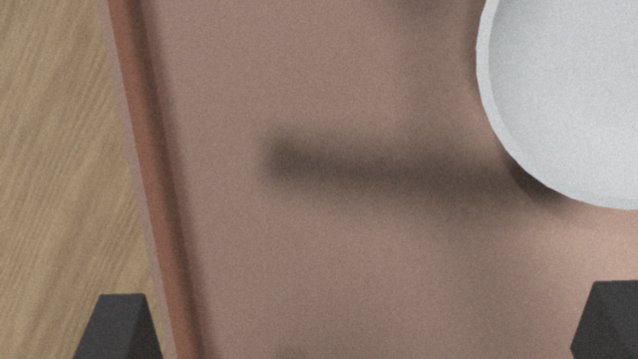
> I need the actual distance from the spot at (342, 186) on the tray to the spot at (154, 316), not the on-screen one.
0.088 m
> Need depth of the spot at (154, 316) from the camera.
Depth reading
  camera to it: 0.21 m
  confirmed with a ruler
0.21 m
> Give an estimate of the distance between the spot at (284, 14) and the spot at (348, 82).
0.026 m
